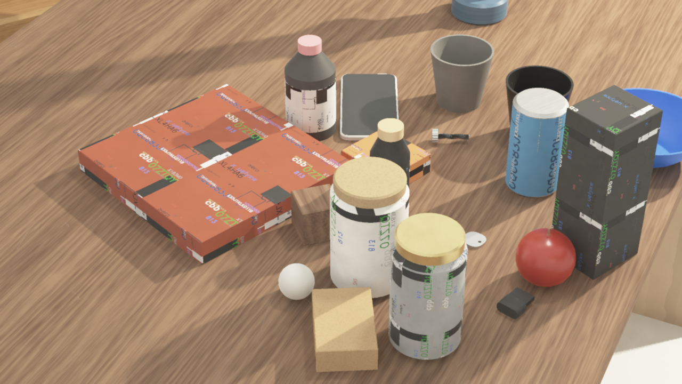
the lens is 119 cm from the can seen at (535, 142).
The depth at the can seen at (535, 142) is 119 cm.
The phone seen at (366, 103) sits 136 cm from the camera.
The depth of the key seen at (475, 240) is 117 cm.
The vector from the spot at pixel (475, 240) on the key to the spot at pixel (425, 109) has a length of 24 cm.
